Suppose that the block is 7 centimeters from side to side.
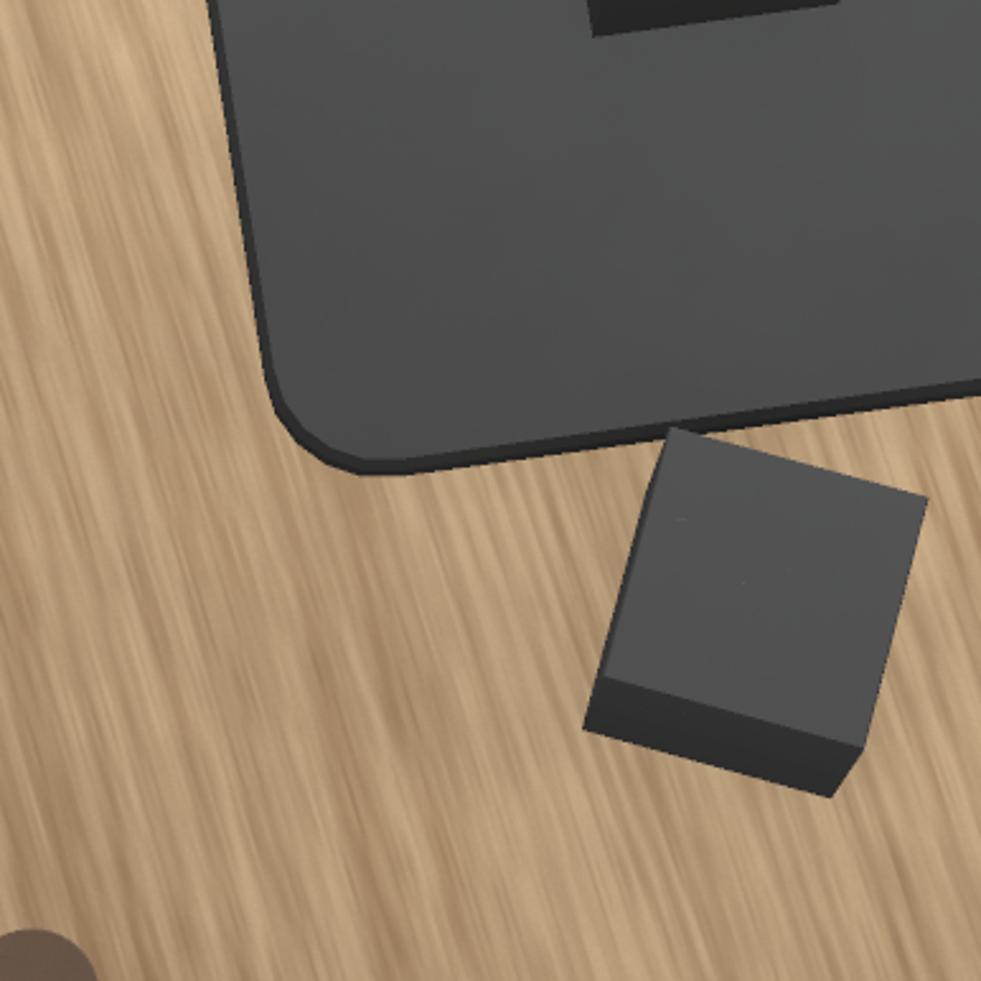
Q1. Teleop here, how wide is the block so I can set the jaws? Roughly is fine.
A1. 7 centimeters

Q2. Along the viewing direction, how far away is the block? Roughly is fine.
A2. 135 centimeters

